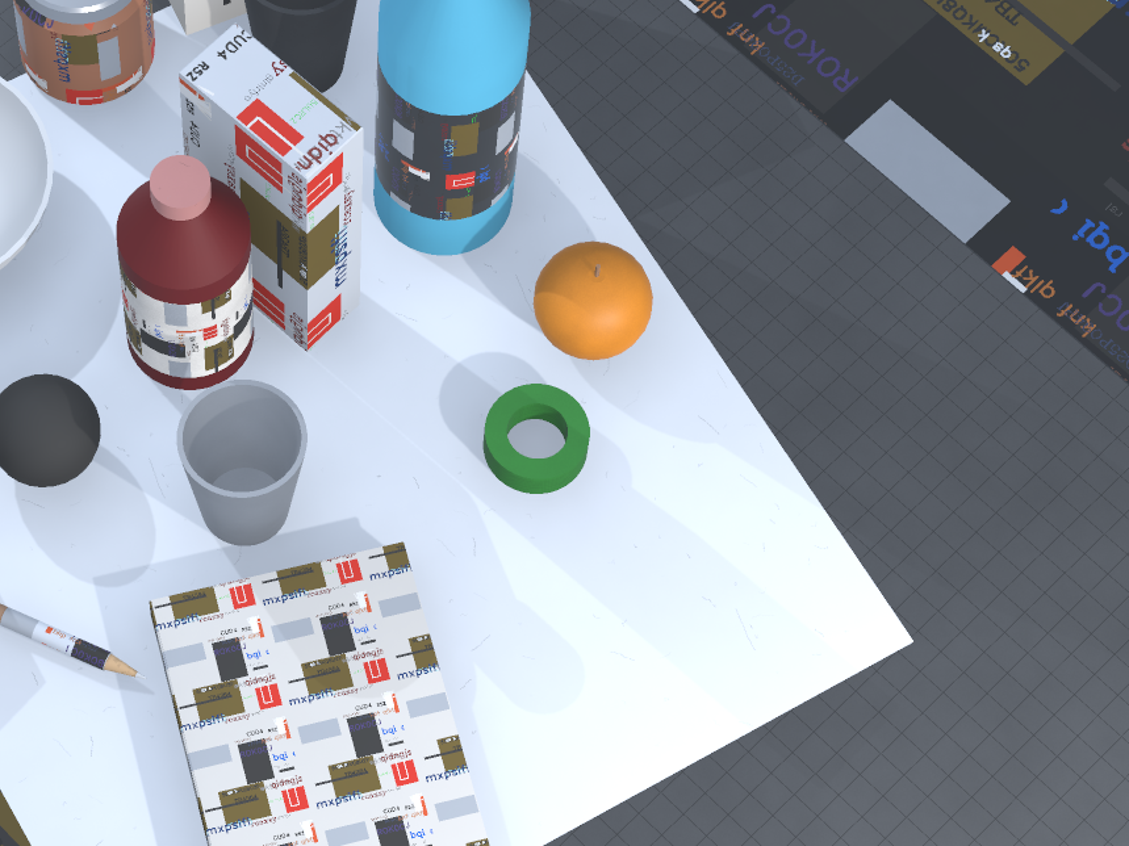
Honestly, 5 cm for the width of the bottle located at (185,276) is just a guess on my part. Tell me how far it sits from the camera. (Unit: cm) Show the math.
True span ≈ 6.6 cm
Edges: (120, 275), (251, 269)
Span in the image = √((251 - 120)² + (275 - 269)²) = 131 px
Focal length ≈ 3590 px
Distance from the camera = focal length · true span / span in the image = 3590 · 6.6 / 131 = 180.9 cm
